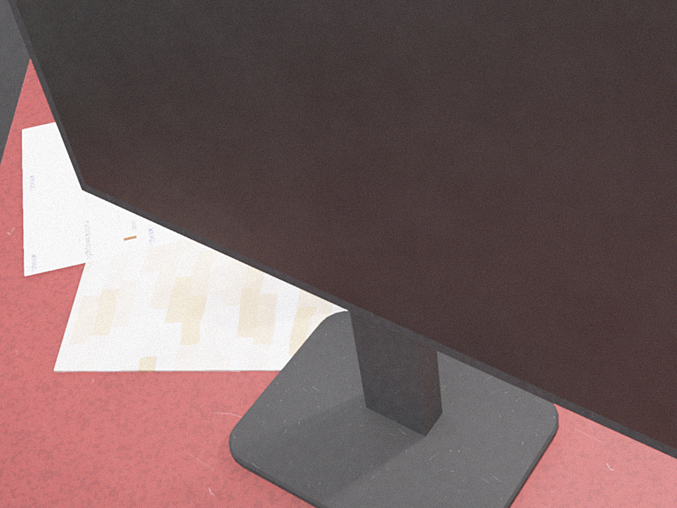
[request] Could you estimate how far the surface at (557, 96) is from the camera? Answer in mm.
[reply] It's 568 mm away.
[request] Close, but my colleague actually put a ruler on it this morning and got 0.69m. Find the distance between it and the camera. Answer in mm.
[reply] Using the given value, 690 mm.
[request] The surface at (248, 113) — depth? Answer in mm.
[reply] 887 mm.
